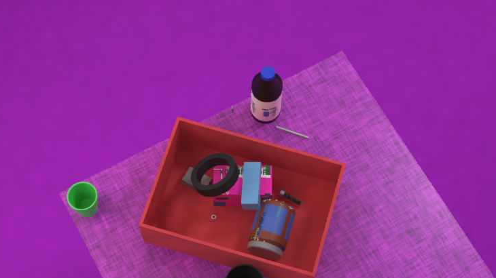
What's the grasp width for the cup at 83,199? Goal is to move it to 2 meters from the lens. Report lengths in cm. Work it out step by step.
Depth ≈ 199.1 cm
Opposite edges: (72, 186), (96, 210)
Size in the image = √((96 - 72)² + (210 - 186)²) = 34 px
Focal length ≈ 910 px
Actual size = depth · size in the image / focal length = 199.1 · 34 / 910 = 7.4 cm
